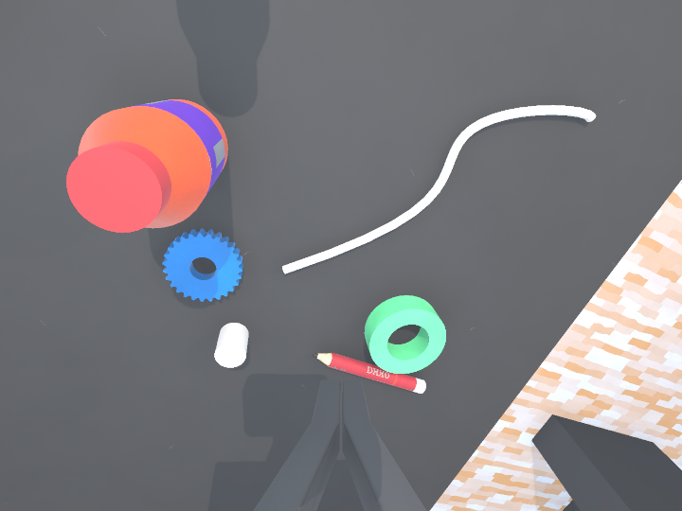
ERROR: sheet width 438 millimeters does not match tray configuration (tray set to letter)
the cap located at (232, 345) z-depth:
258 millimeters
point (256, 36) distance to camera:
208 millimeters
